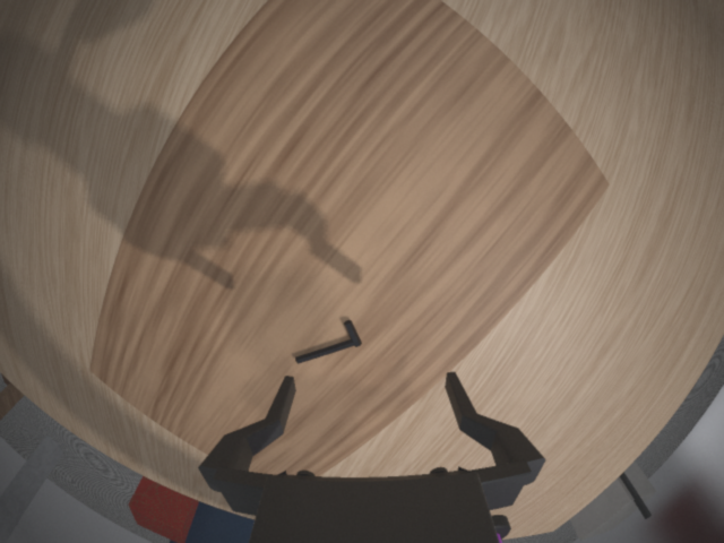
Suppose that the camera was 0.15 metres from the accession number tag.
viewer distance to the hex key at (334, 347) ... 0.184 metres.
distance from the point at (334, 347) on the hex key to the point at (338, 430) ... 0.081 metres.
